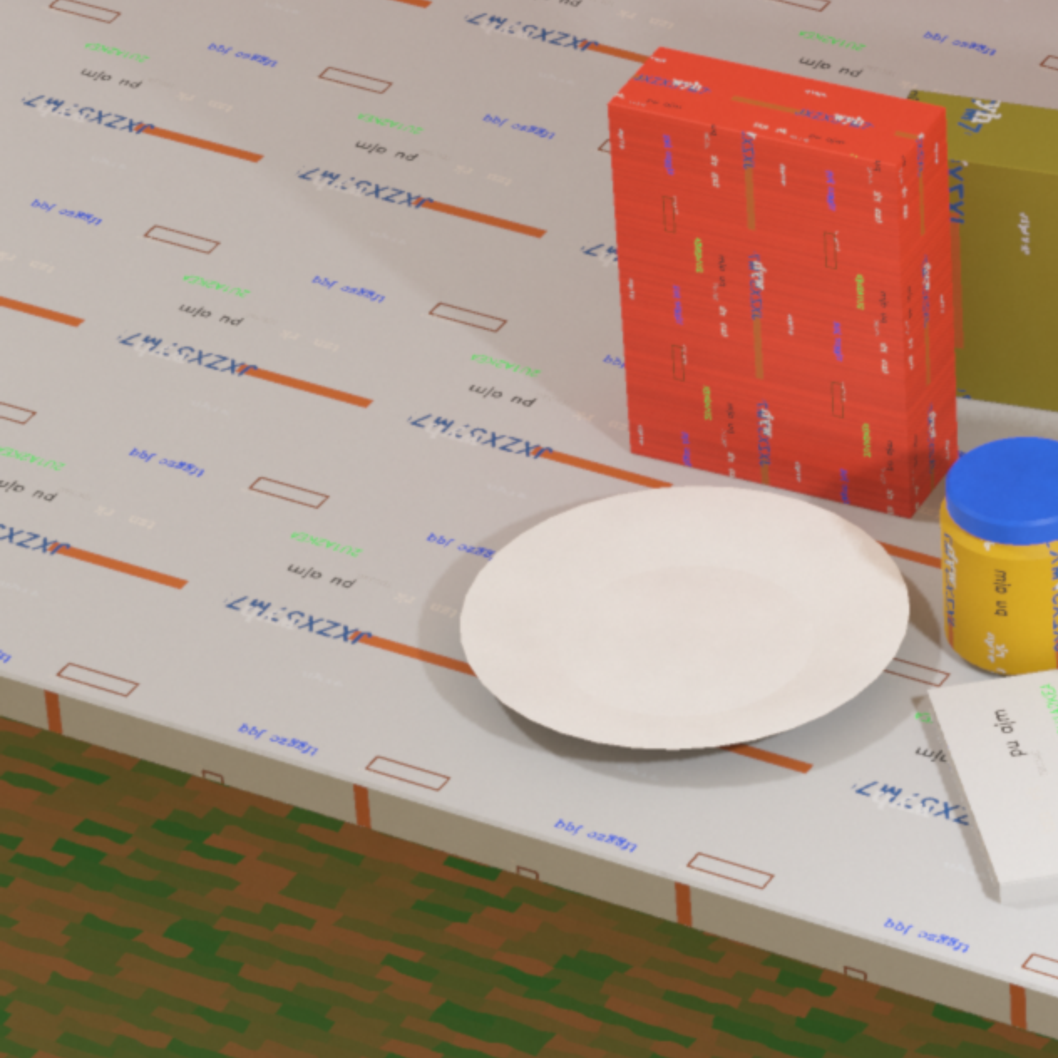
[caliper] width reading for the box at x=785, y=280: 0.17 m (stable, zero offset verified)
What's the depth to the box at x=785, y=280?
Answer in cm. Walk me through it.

Actual size = 17.0 cm (given)
Edges: (619, 288), (952, 276)
Size in the image = √((952 - 619)² + (288 - 276)²) = 333 px
Focal length ≈ 7500 px
Distance from the camera = focal length × actual size / size in the image = 7500 × 17.0 / 333 = 382.9 cm
